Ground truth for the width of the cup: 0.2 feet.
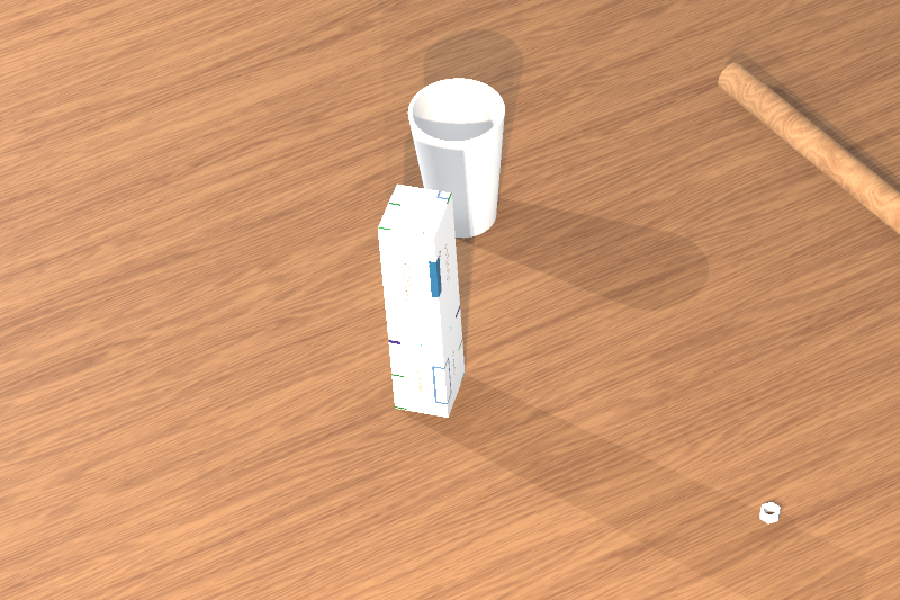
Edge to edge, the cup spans 0.2 feet.
